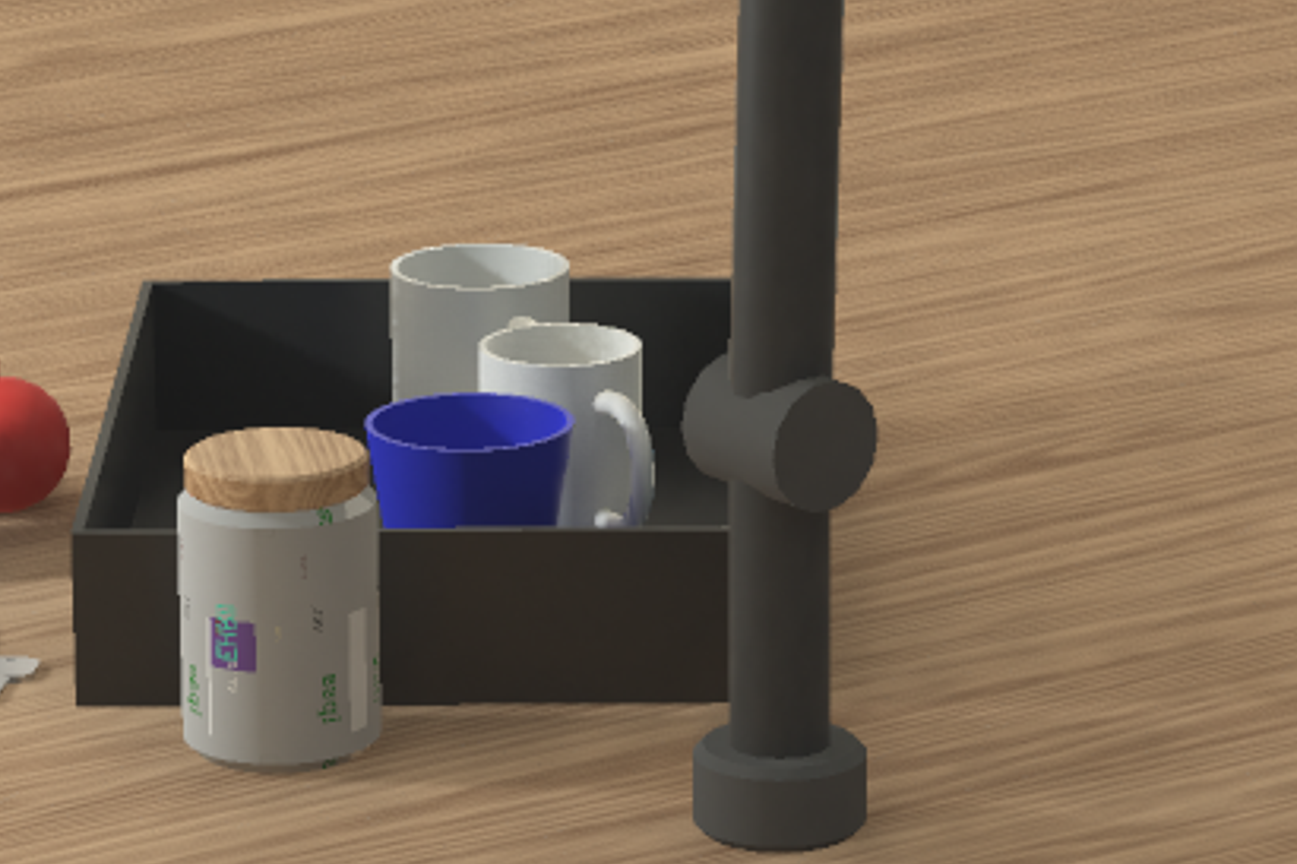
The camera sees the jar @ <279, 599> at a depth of 2.57 meters.
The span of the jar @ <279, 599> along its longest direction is 0.14 meters.
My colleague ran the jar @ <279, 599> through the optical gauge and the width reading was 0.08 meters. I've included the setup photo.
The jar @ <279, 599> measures 0.08 meters across.
